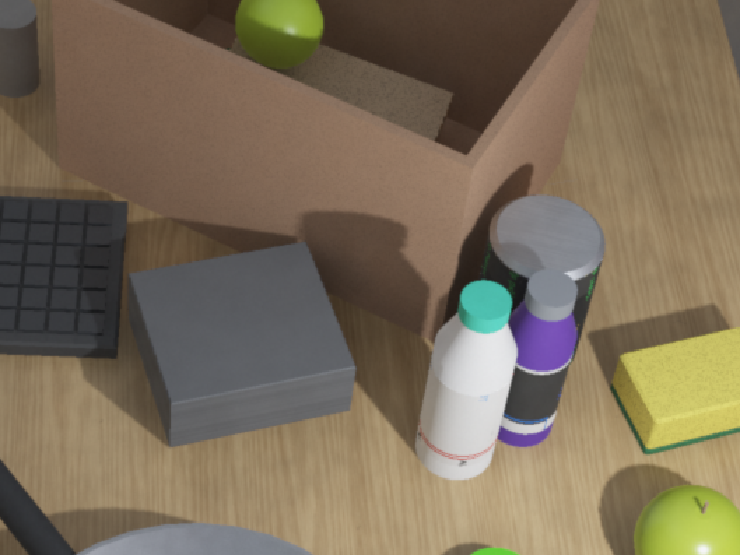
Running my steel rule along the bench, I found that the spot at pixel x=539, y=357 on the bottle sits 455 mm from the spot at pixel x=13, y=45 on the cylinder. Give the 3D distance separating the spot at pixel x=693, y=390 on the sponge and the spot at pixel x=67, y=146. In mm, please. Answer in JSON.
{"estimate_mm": 459}
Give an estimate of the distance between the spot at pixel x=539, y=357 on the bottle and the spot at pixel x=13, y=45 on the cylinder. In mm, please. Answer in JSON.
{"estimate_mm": 455}
